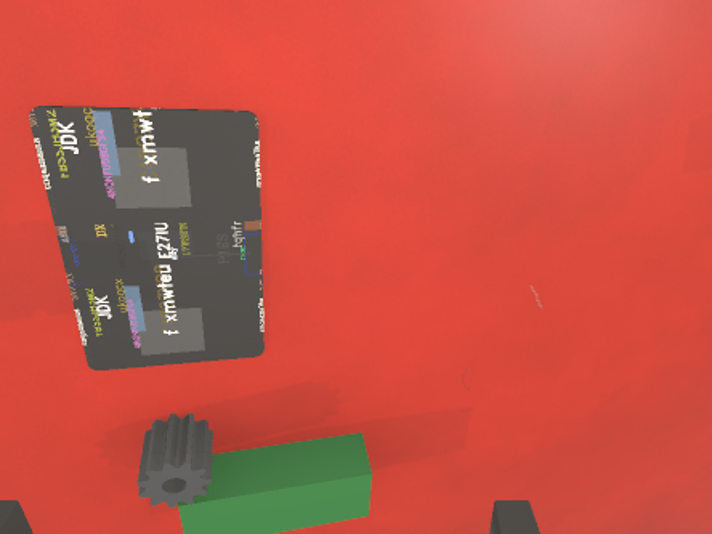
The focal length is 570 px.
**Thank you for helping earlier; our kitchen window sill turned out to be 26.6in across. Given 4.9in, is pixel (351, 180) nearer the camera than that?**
No.

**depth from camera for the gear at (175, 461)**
Approximately 7.6in.

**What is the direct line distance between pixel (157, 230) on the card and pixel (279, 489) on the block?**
Approximately 4.1in.

